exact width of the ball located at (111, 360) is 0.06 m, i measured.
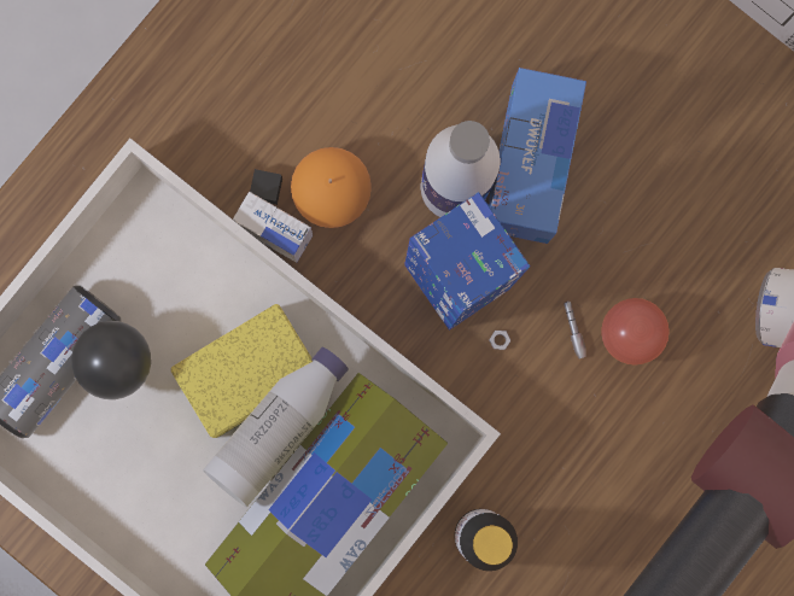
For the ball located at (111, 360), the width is 0.06 m.
